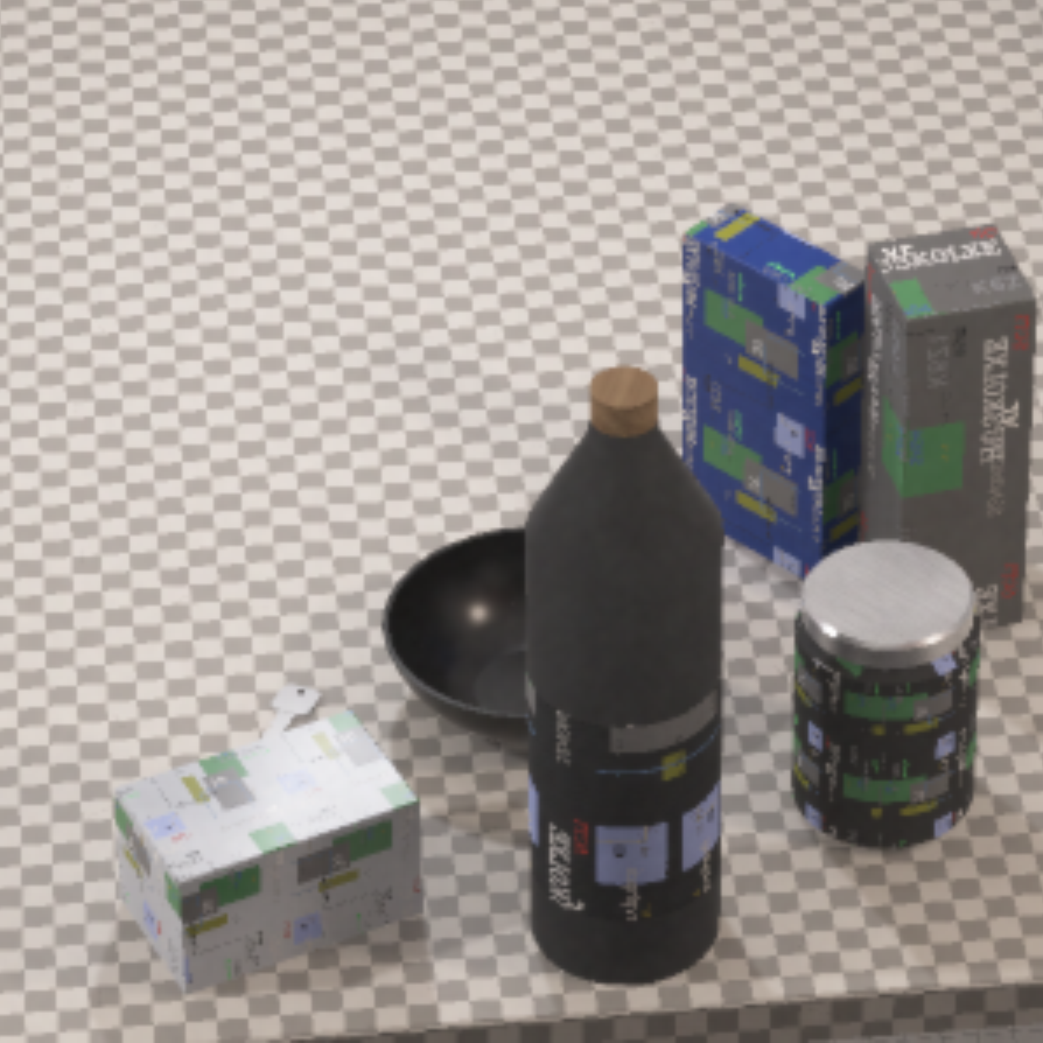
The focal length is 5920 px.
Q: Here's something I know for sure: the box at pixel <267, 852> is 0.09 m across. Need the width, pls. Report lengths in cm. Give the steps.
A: Real size ≈ 9.0 cm (your figure)
Answer: 9.0 cm
